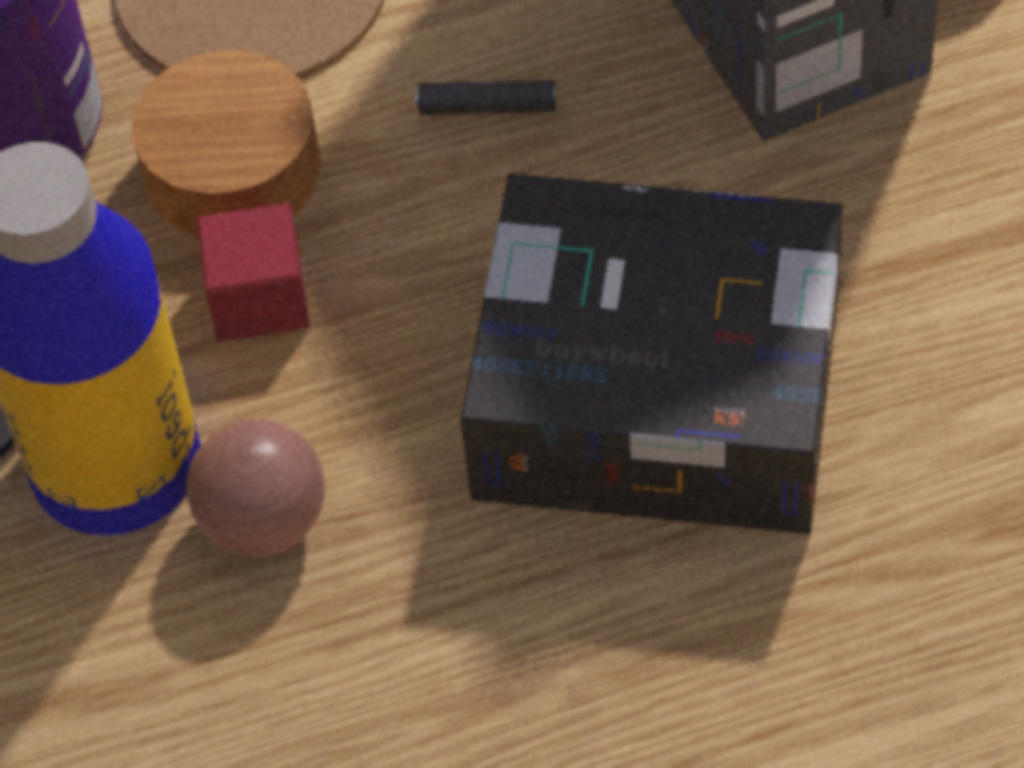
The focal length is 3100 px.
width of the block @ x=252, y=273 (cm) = 3
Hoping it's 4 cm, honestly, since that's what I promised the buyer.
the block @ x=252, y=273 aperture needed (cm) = 3
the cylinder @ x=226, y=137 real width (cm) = 5
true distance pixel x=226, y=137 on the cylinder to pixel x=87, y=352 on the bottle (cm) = 14
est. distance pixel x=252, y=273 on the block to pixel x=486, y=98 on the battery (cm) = 11
